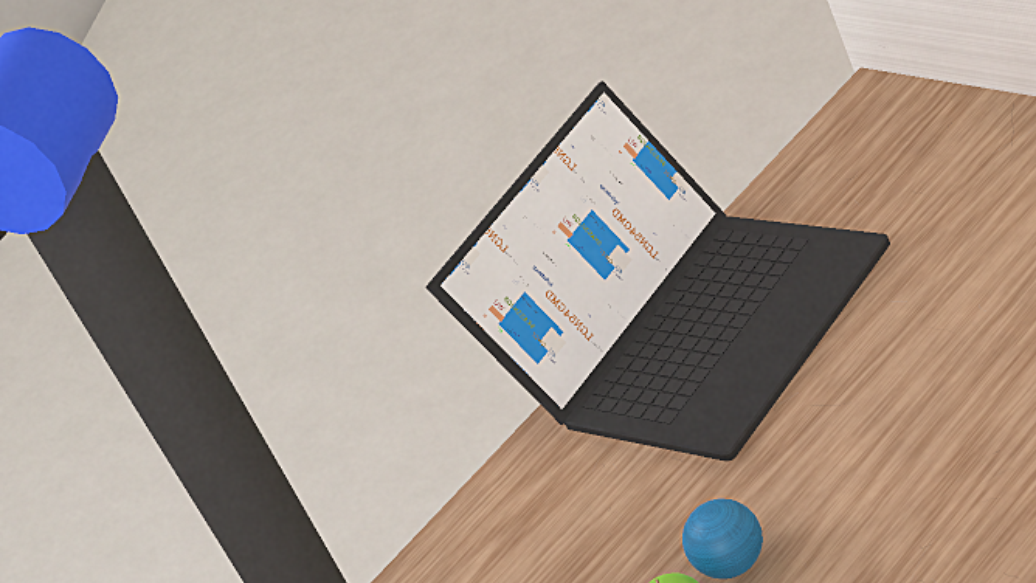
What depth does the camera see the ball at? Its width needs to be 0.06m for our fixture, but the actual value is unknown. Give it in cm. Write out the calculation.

True span ≈ 6.8 cm
Edges: (683, 538), (762, 538)
Span in the image = 762 − 683 = 79 px
Focal length ≈ 2240 px
Depth = focal length × true span / span in the image = 2240 × 6.8 / 79 = 192.8 cm
